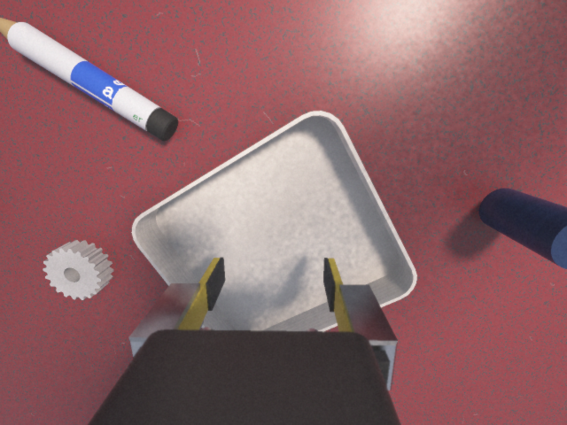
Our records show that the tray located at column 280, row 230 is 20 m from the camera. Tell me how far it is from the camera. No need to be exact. I think there's been a mix-up: it looks like 20 centimeters, not 20 m.
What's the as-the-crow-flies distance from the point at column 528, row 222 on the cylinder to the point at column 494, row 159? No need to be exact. 5 centimeters
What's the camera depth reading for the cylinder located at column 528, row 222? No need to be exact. 15 centimeters
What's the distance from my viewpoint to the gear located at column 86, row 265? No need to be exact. 21 centimeters
